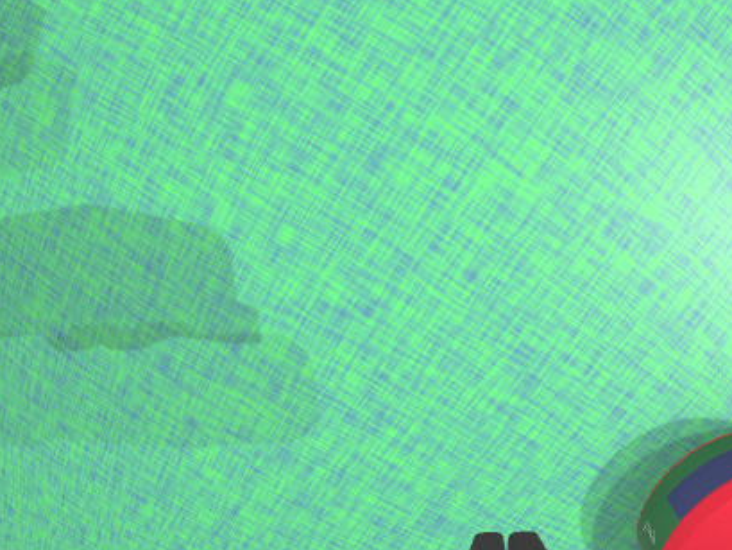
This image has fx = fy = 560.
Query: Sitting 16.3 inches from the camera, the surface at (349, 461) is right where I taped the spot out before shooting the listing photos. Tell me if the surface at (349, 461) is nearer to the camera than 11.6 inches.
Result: No
